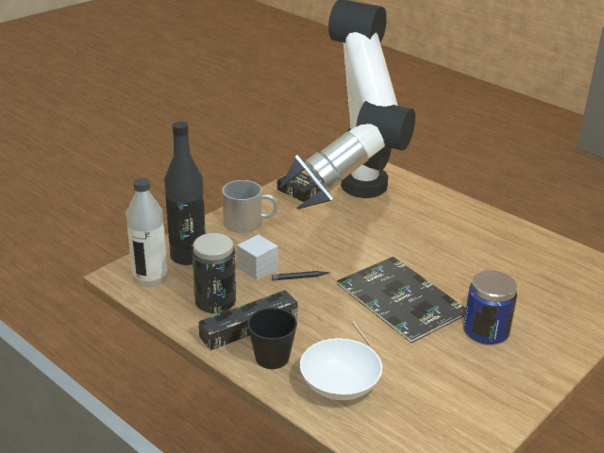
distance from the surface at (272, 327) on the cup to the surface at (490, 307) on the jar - 0.4 m
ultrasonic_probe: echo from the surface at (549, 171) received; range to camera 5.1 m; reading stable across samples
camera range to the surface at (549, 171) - 5.1 m
